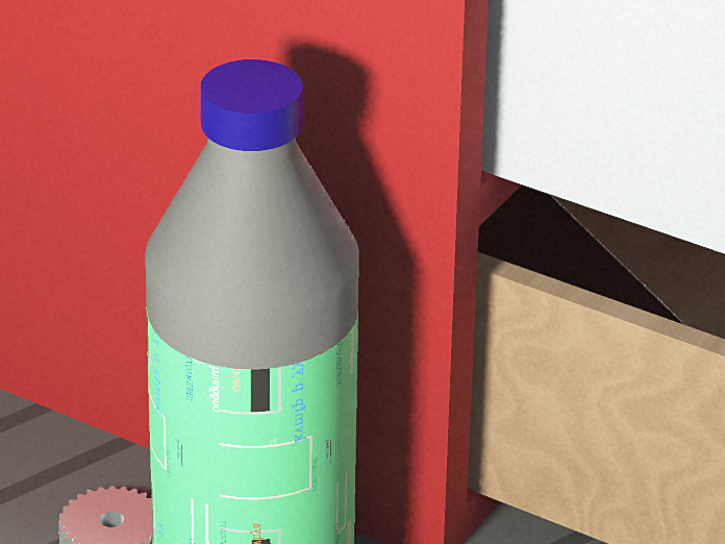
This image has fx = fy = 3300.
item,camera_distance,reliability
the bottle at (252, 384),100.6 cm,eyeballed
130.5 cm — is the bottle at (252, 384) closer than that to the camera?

Yep

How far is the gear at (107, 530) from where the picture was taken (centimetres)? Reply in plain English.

Roughly 109.1 cm from the viewpoint.

